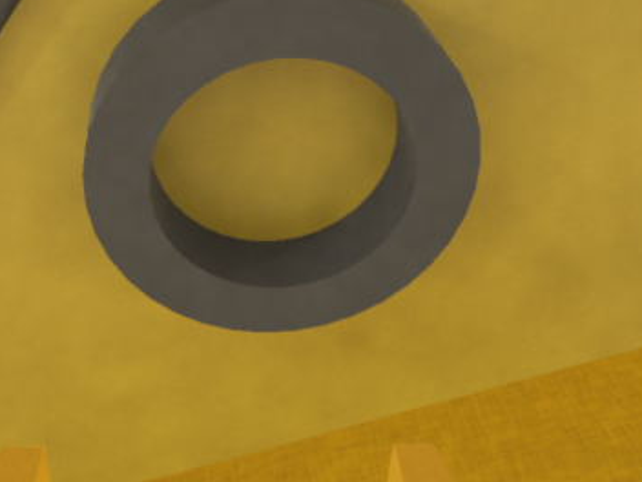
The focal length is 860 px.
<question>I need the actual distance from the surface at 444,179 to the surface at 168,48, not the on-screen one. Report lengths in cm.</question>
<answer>8.8 centimeters</answer>
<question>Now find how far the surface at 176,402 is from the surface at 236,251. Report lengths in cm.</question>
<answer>7.8 centimeters</answer>
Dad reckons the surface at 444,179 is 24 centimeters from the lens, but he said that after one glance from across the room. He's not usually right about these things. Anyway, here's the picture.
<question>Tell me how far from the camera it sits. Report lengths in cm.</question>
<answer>25 centimeters</answer>
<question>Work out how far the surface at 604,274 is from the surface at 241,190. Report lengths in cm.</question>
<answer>13.4 centimeters</answer>
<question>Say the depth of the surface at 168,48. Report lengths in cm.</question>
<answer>21.2 centimeters</answer>
